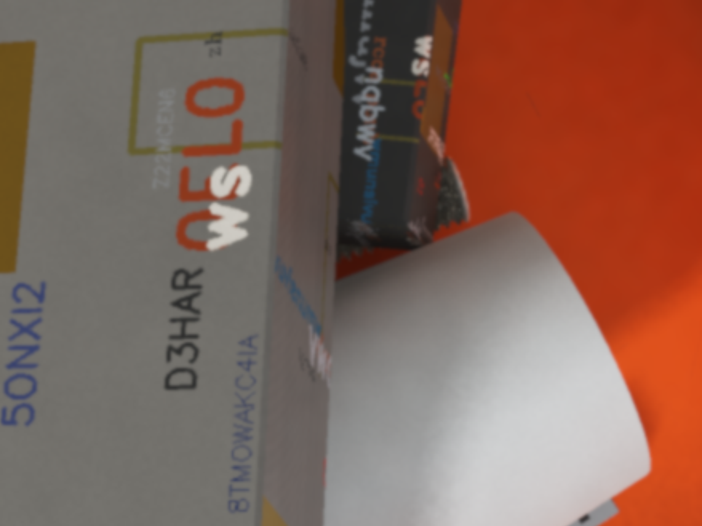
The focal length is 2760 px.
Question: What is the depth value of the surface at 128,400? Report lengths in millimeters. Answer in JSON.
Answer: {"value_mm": 368}

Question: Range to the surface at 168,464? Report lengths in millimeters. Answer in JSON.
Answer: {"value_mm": 363}

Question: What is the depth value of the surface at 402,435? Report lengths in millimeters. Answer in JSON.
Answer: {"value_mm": 402}

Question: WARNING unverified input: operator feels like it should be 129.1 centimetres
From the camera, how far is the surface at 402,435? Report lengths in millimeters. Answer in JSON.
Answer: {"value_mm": 402}

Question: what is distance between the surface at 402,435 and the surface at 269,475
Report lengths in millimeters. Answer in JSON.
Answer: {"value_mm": 43}

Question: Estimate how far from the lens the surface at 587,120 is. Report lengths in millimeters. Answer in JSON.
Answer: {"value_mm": 472}

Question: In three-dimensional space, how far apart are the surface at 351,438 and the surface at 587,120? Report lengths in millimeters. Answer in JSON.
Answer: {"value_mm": 95}

